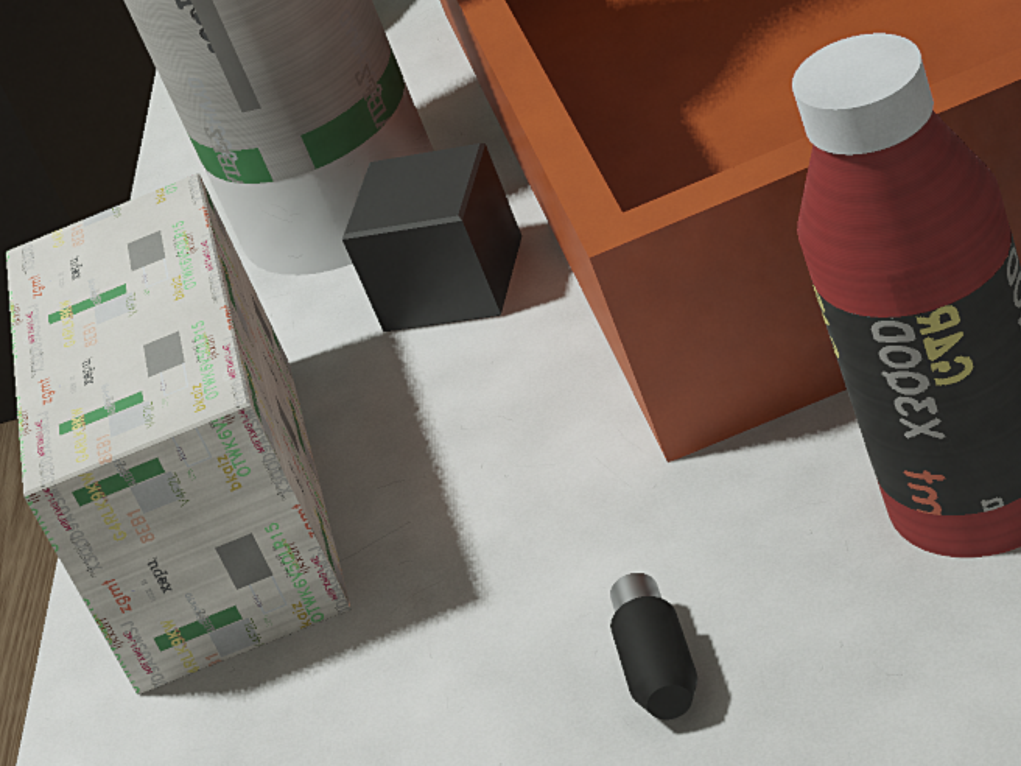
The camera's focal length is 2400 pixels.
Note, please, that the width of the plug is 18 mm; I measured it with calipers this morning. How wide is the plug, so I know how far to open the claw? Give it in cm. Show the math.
Real size ≈ 1.8 cm (from the question)
No estimate is needed, so the answer is 1.8 cm.
